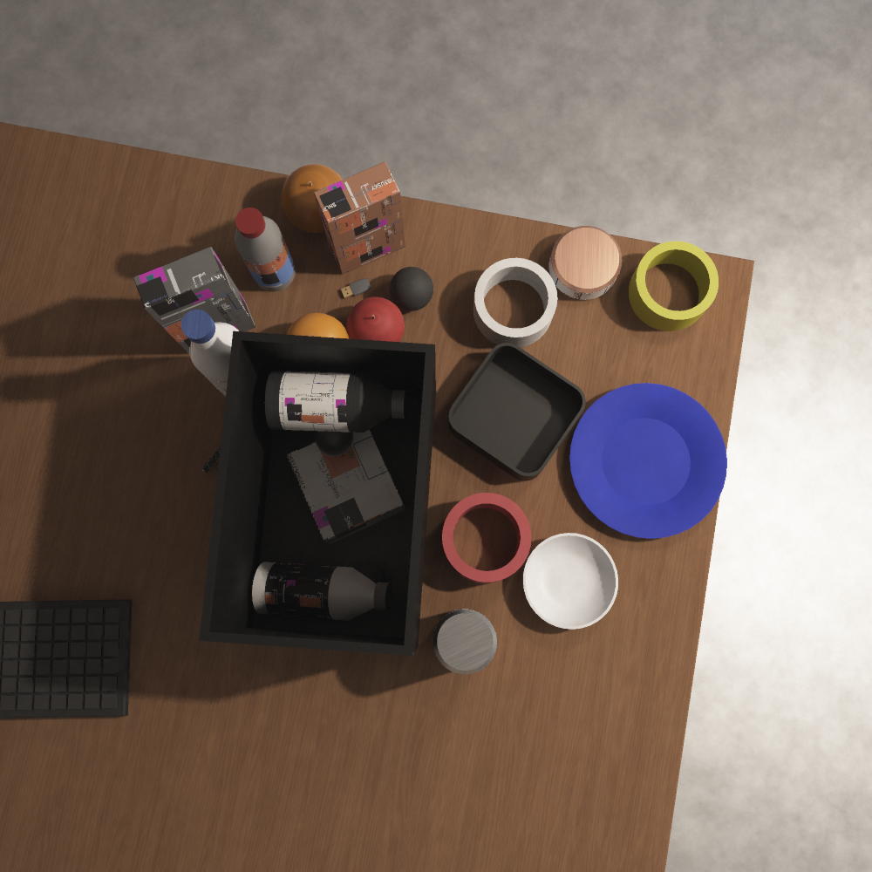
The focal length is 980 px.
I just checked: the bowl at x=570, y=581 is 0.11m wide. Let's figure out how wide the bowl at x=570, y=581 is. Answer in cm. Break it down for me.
Actual size = 11.0 cm (as stated)
Answer: 11.0 cm
